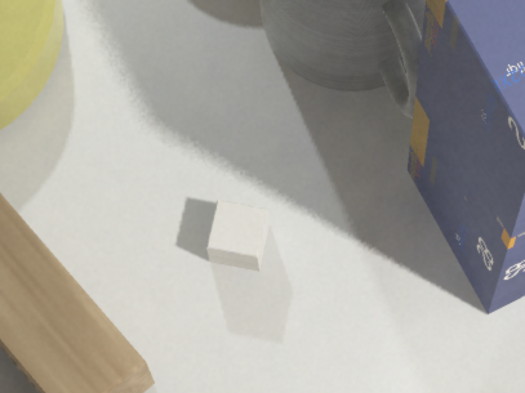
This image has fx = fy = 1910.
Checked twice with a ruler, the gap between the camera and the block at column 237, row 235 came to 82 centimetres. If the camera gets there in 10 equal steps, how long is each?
8.2 centimetres.
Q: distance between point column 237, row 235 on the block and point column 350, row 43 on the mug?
~9.5 centimetres.
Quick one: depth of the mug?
~80.6 centimetres.
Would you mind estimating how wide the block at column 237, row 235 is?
~2.4 centimetres.
